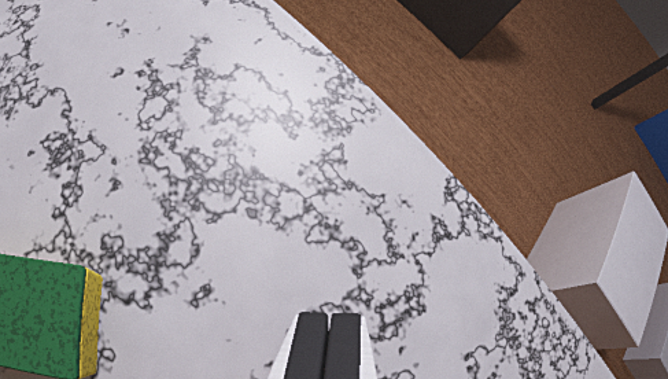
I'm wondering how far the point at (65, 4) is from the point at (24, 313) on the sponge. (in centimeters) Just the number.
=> 27
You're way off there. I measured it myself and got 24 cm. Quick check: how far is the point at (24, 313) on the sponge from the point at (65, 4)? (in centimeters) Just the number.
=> 24
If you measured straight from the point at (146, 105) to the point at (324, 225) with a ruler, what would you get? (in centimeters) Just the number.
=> 14
